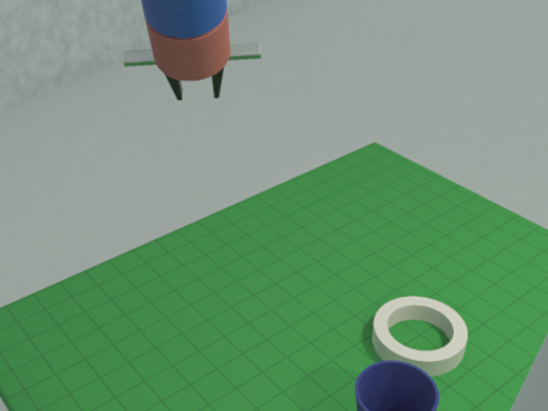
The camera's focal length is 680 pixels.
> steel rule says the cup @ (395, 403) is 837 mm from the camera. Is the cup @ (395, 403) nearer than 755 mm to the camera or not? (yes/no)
no
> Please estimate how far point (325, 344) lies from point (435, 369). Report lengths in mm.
158
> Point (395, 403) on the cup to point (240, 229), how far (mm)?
486
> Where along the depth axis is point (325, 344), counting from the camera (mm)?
988
